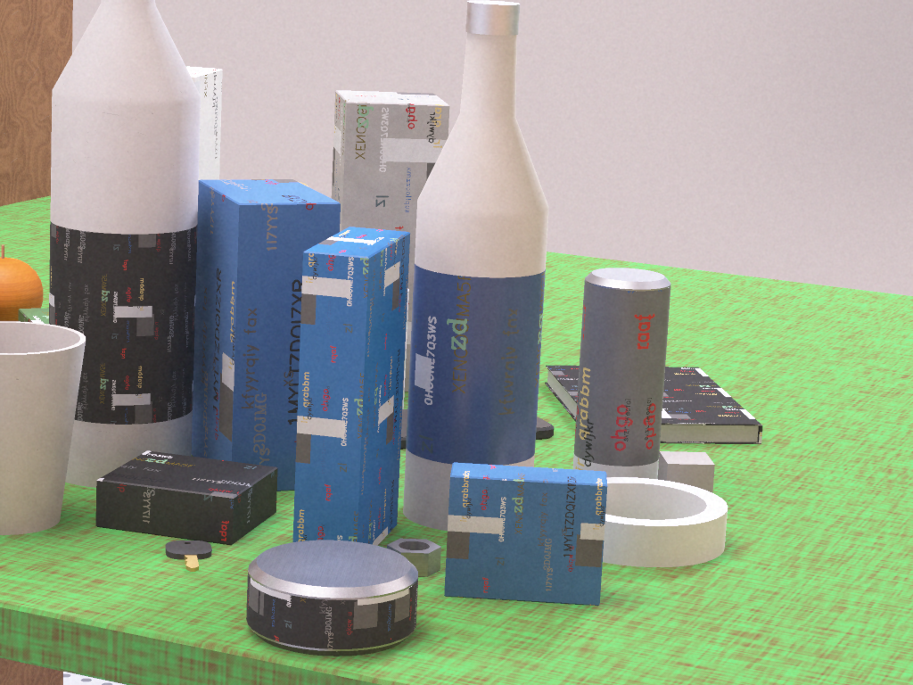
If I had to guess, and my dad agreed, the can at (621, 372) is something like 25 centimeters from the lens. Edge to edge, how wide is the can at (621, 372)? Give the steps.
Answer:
Depth ≈ 143.5 cm
Endpoints: (578, 370), (664, 375)
Span in pixels = √((664 − 578)² + (375 − 370)²) = 86 px
Focal length ≈ 2340 px
Real span = depth × span in pixels ÷ focal length = 143.5 × 86 ÷ 2340 = 5.3 cm
